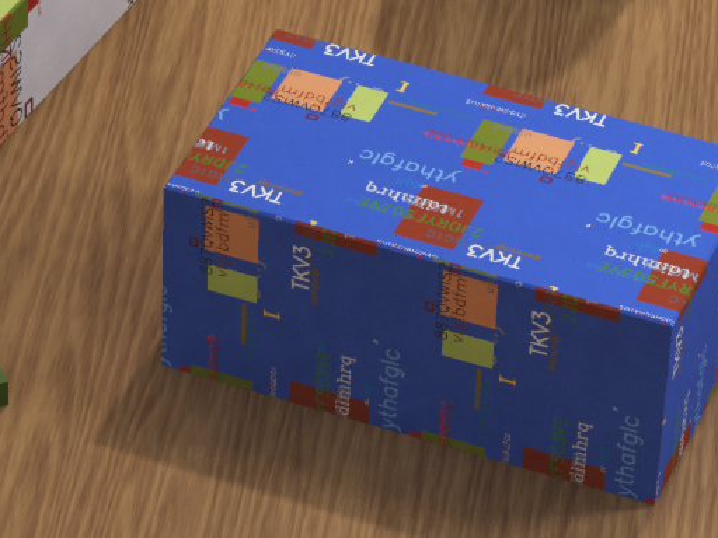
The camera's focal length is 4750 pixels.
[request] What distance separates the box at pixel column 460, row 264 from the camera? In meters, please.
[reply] 1.36m
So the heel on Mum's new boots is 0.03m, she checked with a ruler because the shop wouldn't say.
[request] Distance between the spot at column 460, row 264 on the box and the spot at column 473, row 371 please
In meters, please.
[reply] 0.04m
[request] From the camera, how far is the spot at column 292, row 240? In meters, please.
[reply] 1.38m
